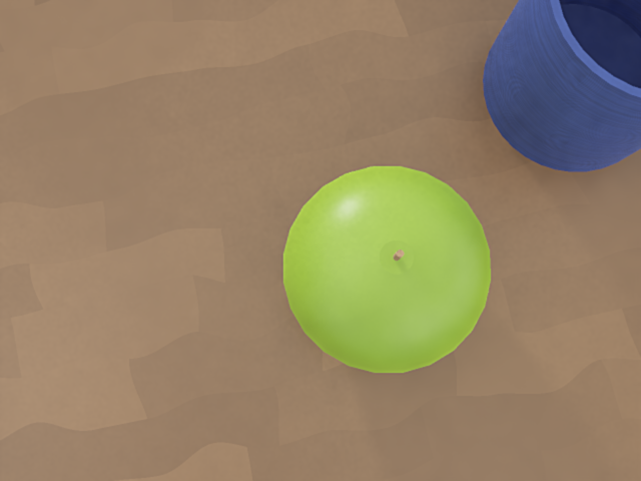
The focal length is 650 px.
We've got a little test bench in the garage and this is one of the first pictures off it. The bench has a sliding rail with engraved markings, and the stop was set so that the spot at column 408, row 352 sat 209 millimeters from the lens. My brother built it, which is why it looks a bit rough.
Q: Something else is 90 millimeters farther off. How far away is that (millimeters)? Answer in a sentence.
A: Going by the figure you gave, it's 299 millimeters.
